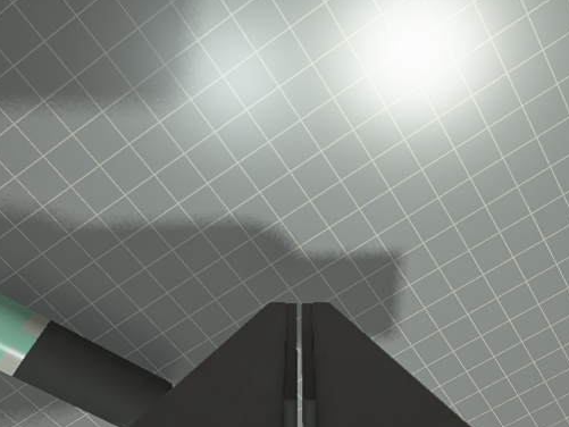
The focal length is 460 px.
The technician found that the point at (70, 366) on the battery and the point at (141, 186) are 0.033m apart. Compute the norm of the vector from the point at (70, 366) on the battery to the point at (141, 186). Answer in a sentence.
The direct distance between the point at (70, 366) on the battery and the point at (141, 186) works out to 0.033m.
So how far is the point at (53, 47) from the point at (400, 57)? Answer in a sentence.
From the point at (53, 47) to the point at (400, 57) it is 0.053m.
